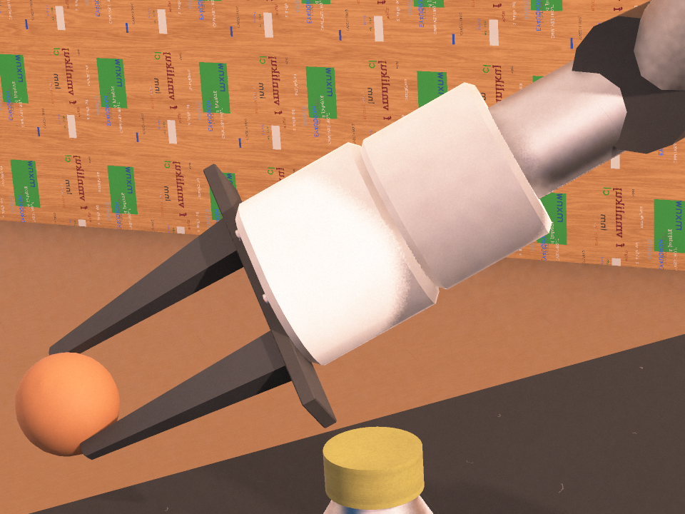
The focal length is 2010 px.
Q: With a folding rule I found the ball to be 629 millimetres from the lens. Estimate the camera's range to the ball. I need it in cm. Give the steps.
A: Depth ≈ 62.9 cm (as stated)
There's nothing to calculate: the depth is 62.9 cm.
